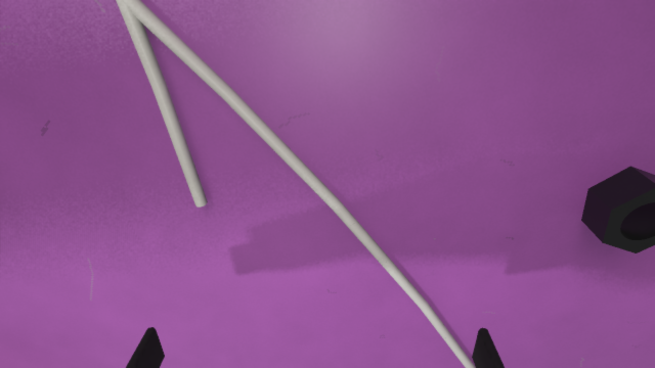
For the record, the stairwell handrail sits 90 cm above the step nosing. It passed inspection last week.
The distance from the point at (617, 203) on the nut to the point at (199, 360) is 20.3 cm.
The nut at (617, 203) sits 12.3 cm from the camera.
